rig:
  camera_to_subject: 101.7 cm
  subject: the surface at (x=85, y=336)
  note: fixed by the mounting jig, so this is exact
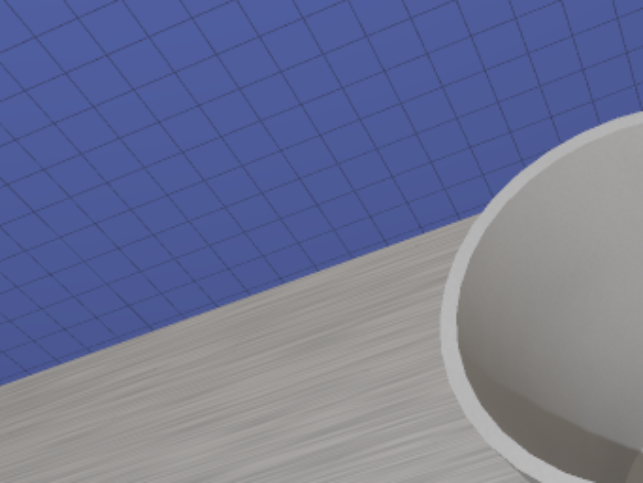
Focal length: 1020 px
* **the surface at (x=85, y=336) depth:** 101.7 cm
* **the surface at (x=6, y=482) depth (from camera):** 38.8 cm
